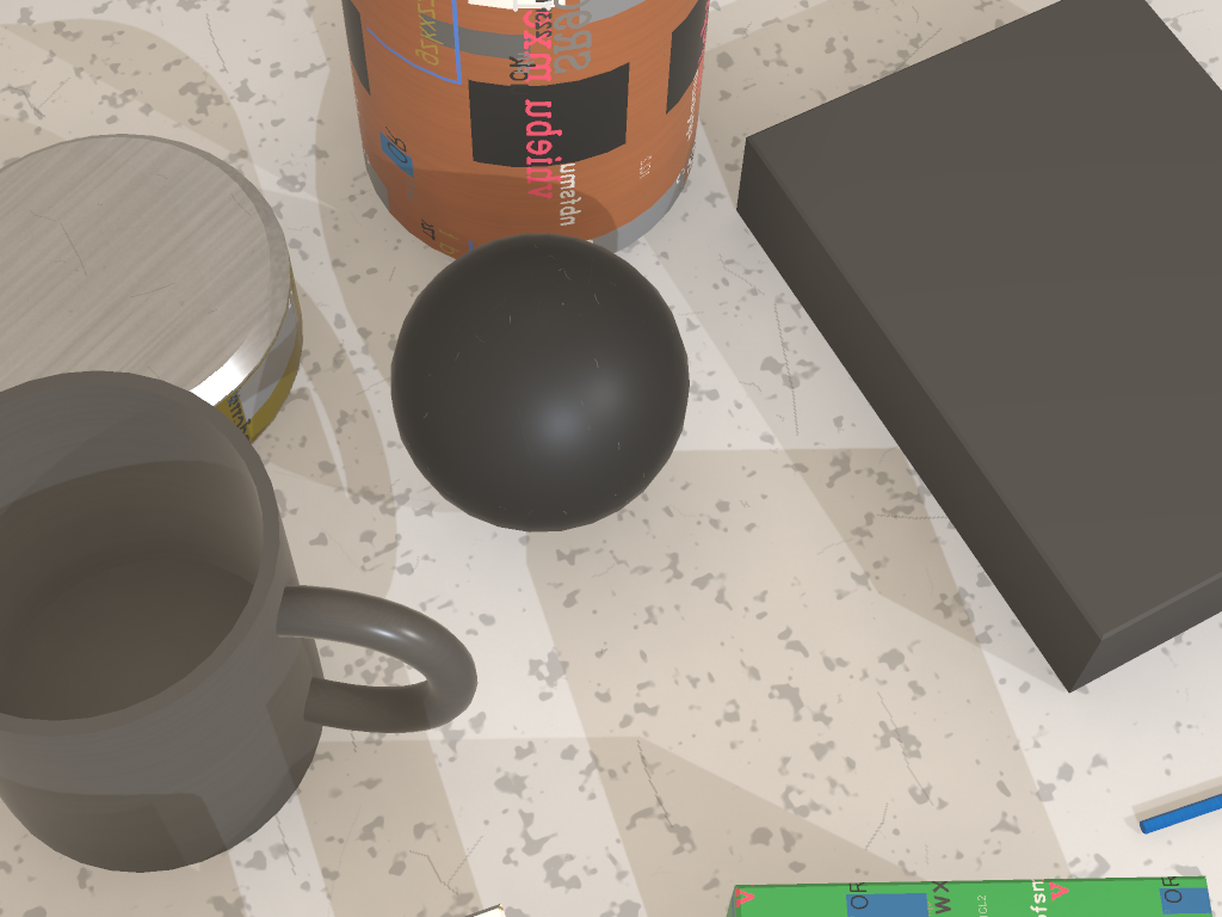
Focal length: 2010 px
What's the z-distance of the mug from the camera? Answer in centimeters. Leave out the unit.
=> 45.5
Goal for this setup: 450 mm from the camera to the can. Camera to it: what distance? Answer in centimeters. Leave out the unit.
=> 46
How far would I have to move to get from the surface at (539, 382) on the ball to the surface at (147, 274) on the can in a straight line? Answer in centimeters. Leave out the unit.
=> 10.4
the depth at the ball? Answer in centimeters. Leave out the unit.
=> 41.7
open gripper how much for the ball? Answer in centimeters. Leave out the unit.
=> 6.5
